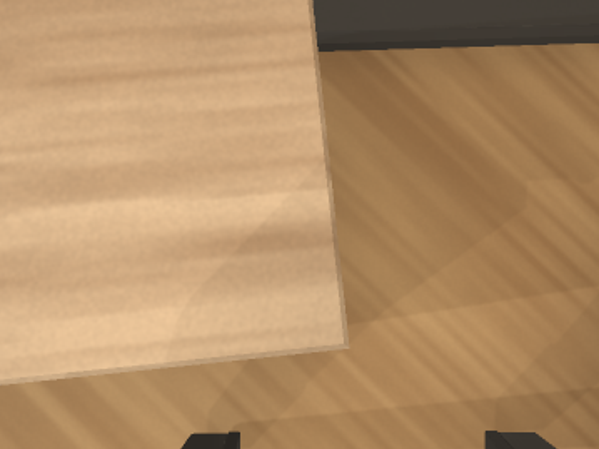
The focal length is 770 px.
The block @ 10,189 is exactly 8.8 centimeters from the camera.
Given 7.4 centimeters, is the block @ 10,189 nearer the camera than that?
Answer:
No
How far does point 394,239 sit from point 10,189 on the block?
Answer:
8.3 centimeters
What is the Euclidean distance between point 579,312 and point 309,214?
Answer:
8.5 centimeters
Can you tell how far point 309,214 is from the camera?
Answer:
9 centimeters
